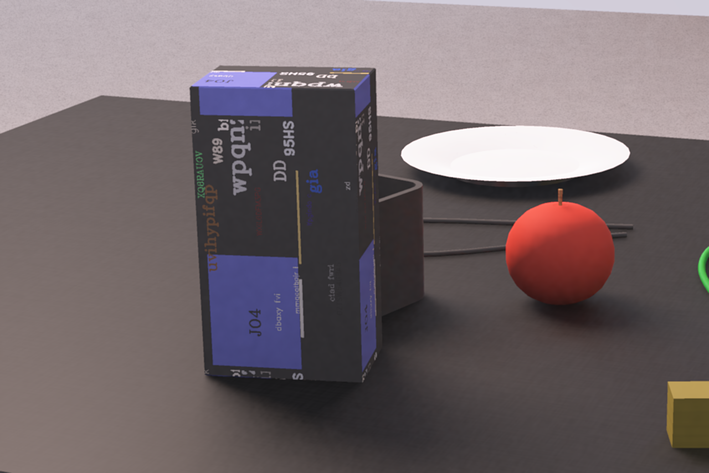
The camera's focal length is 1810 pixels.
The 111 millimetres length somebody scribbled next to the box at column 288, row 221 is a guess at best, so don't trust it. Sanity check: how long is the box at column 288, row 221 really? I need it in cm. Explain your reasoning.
Distance from the camera: about 102.9 cm
Edges: (282, 66), (289, 379)
Size in pixels = sqrt((289 - 282)^2 + (379 - 66)^2) = 313 px
Physical size = distance from the camera * size in pixels / focal length = 102.9 * 313 / 1810 = 17.8 cm
